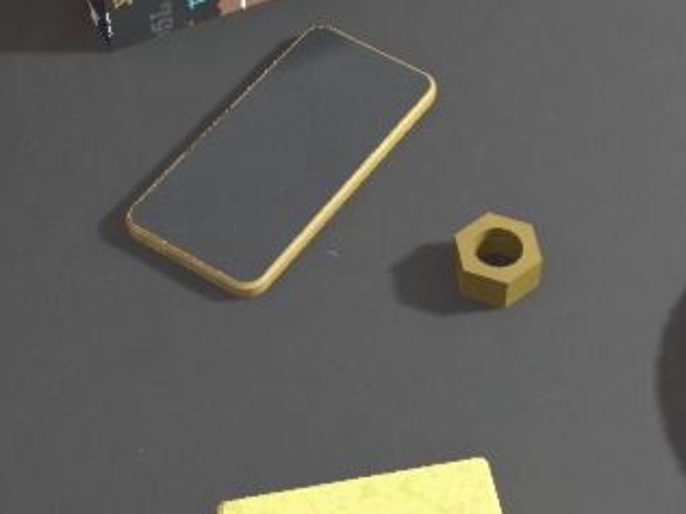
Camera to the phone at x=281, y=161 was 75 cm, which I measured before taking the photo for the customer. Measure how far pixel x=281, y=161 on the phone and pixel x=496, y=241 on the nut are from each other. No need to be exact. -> I get 10 cm.
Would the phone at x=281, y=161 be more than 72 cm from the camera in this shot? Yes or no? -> yes
